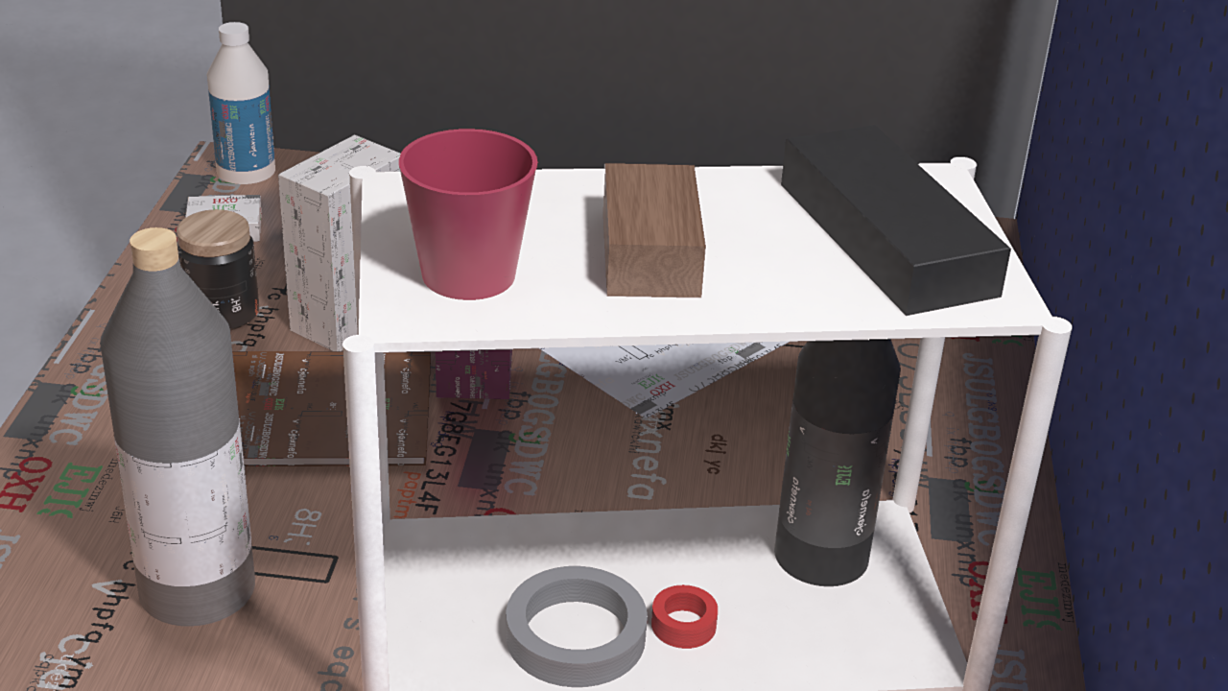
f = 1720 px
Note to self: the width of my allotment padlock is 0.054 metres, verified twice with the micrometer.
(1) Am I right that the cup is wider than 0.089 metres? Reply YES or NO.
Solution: NO
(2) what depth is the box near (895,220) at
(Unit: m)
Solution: around 1.107 metres
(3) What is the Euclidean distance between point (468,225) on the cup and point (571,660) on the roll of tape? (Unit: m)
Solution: around 0.361 metres
